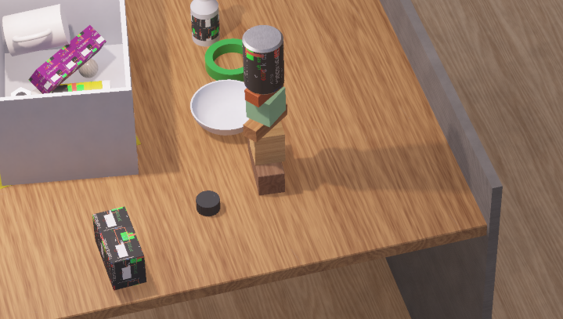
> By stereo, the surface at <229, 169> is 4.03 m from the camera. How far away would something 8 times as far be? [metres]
32.24 m
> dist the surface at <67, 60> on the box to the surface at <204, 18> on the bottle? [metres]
About 0.3 m
